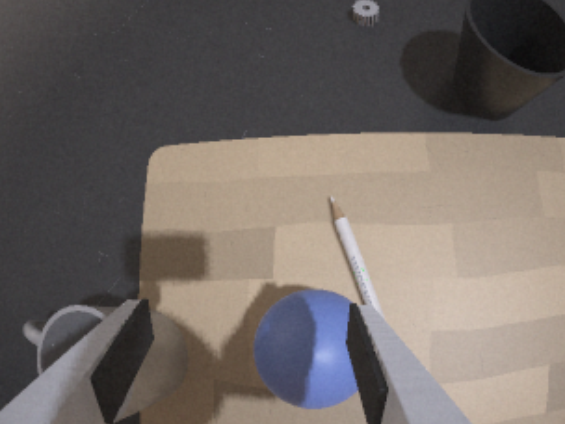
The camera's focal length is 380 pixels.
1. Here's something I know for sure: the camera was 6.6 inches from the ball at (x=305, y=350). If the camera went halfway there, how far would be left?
That would be 3.3 inches.
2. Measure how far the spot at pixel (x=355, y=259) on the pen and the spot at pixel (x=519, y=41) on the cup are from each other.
It comes to 8.1 inches.
